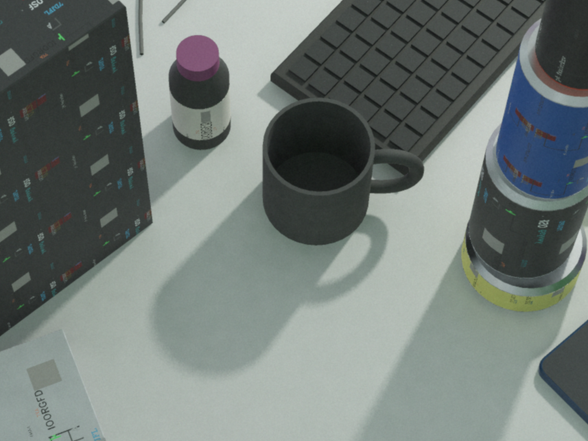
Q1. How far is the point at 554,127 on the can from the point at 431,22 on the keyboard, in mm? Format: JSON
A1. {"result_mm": 312}

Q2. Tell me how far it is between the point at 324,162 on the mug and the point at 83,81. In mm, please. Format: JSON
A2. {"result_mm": 284}

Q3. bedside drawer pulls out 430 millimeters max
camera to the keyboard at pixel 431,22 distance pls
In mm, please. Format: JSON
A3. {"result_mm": 1309}

